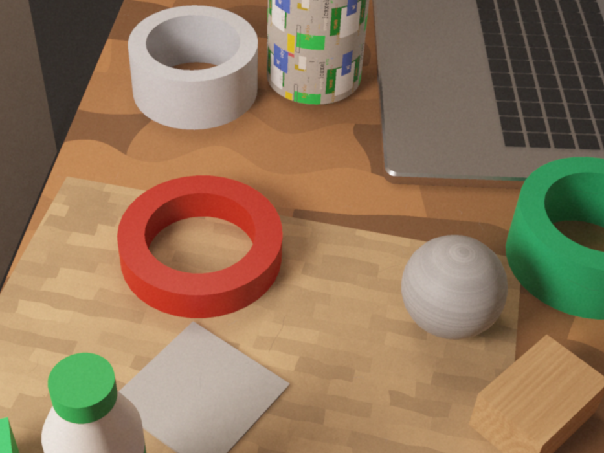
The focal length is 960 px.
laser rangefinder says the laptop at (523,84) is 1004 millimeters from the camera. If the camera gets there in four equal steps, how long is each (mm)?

251 millimeters

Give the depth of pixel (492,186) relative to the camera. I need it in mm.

912 millimeters

